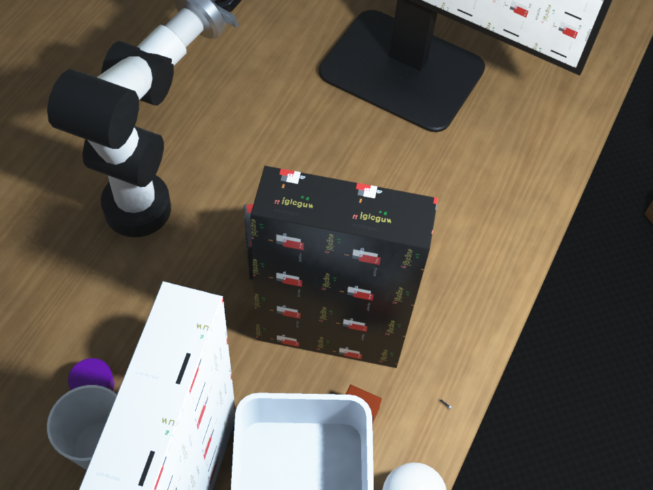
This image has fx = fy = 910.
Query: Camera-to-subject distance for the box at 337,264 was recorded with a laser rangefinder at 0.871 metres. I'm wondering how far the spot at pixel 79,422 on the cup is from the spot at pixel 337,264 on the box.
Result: 0.339 metres.
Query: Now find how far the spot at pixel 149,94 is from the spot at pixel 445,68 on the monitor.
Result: 0.416 metres.
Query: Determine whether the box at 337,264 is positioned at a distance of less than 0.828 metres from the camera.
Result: Nope.
